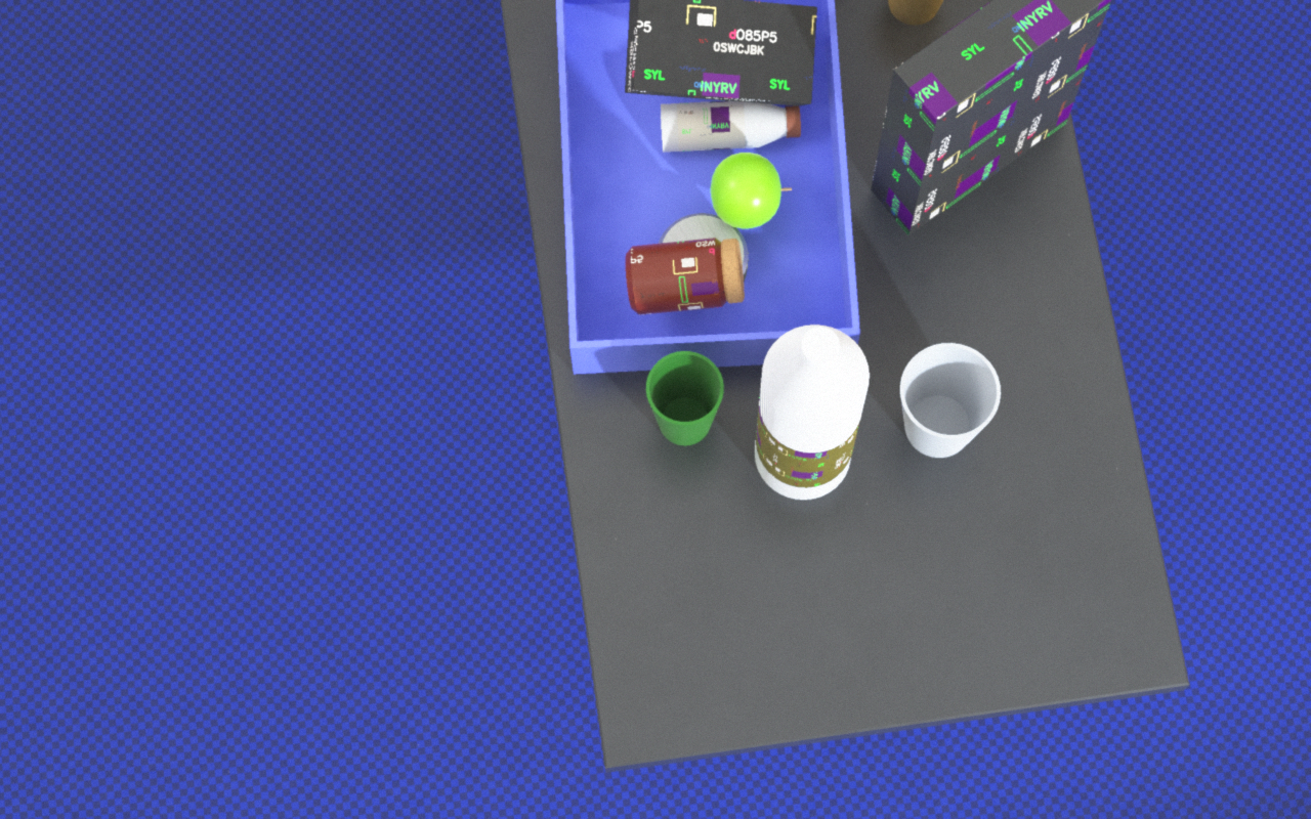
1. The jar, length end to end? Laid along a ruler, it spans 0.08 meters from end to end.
0.08 meters
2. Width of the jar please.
0.05 meters
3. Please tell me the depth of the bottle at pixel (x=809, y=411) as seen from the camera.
1.54 meters
